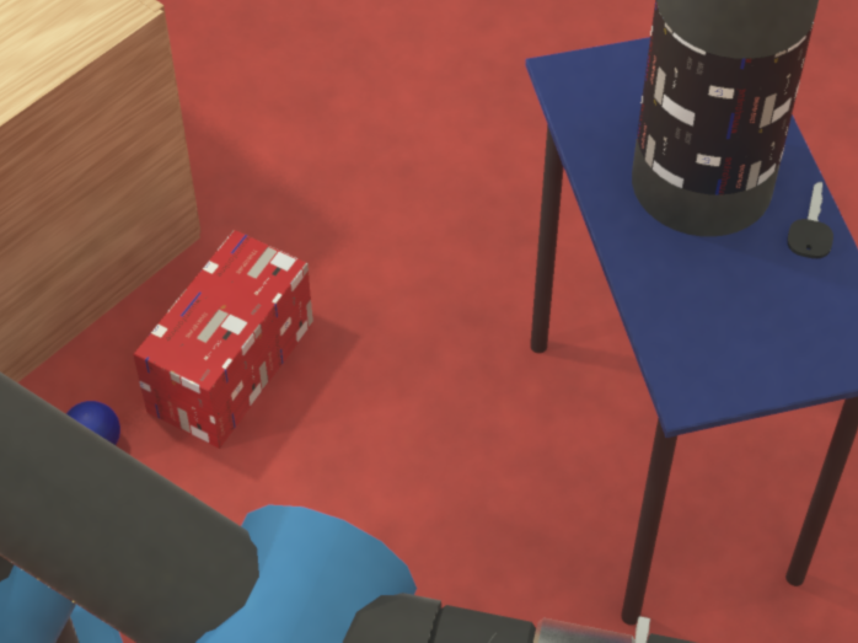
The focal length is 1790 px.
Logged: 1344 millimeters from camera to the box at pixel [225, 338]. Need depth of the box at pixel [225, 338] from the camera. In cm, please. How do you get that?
Depth ~ 134.4 cm (given)
So the depth is 134.4 cm.
